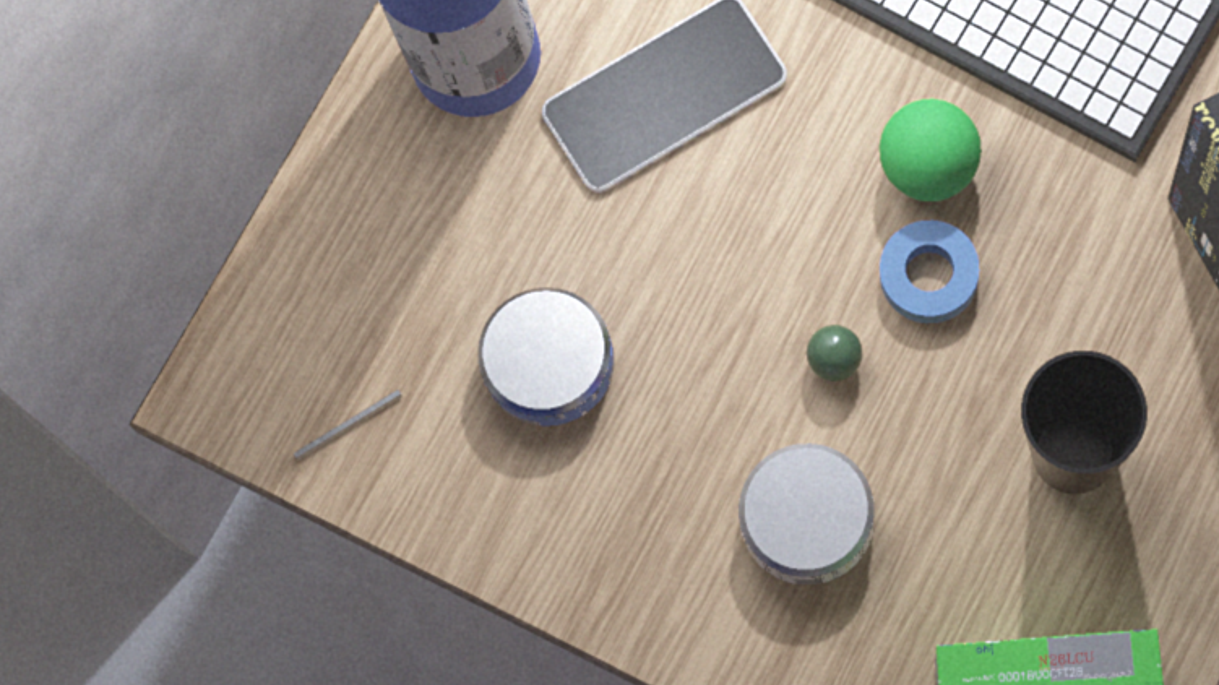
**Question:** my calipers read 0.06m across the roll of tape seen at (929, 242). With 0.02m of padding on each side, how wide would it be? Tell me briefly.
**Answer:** That comes to 0.1m.

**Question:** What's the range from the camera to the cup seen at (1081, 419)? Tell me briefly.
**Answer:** 1.82m.

